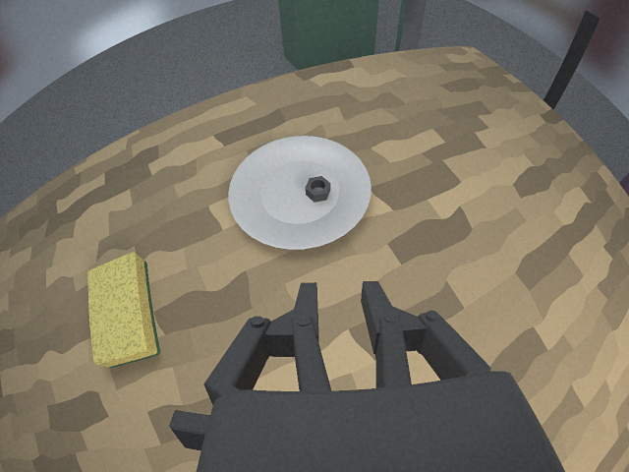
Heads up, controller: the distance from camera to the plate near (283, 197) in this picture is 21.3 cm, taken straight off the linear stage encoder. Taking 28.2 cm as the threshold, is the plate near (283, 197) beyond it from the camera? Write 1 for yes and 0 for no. 0
